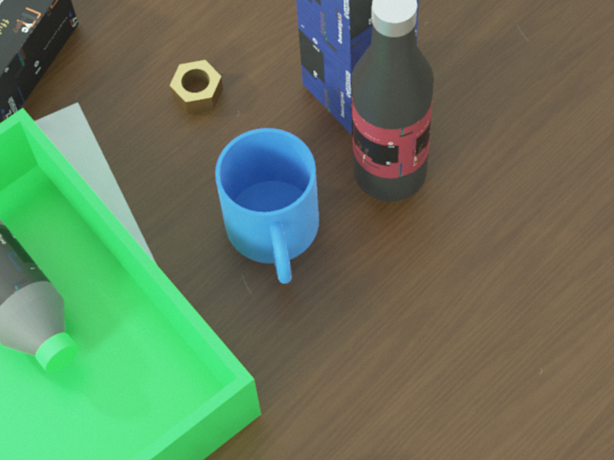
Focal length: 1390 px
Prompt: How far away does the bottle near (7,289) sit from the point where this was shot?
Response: Around 1055 mm

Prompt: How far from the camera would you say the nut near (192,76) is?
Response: Around 1197 mm

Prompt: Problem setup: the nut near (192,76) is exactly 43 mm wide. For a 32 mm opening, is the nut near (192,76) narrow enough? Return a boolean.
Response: False

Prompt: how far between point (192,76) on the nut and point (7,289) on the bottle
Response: Around 261 mm

